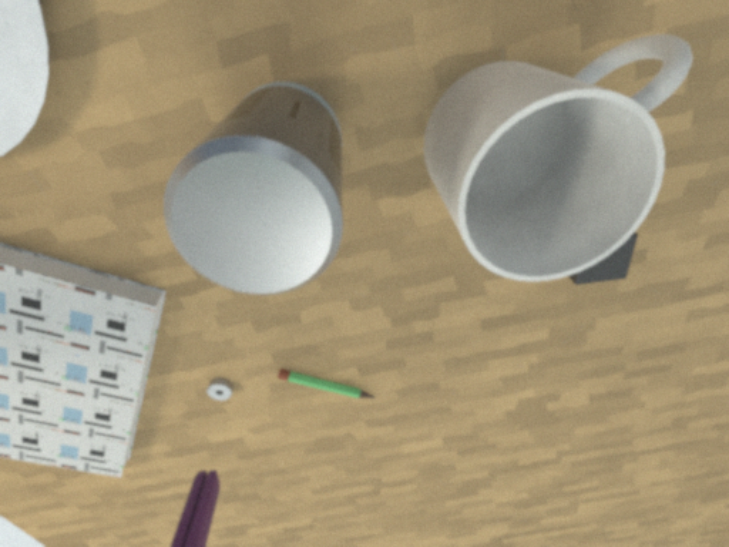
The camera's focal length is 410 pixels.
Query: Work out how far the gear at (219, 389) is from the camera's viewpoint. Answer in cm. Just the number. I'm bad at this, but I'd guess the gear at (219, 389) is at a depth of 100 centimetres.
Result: 36.1
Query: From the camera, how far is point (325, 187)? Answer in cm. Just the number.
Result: 14.7
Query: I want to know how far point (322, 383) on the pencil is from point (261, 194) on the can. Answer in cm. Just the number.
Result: 25.3
